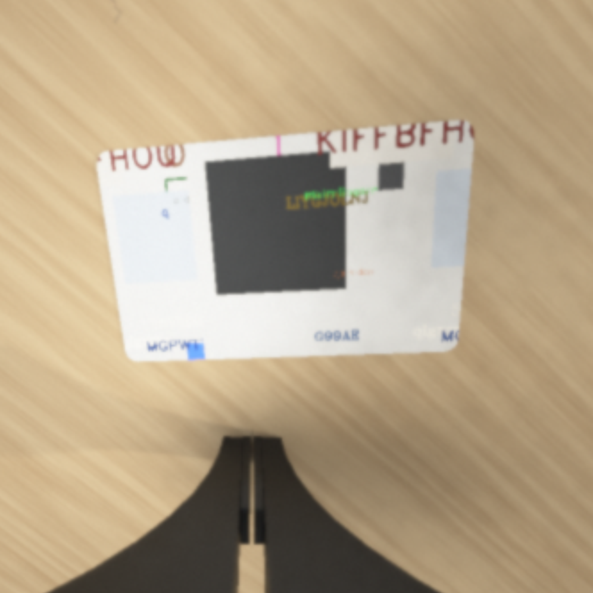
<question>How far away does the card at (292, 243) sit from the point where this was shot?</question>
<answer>3.9 in</answer>
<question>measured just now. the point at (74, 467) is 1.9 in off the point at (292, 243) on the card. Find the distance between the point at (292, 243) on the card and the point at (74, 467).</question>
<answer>1.9 in</answer>
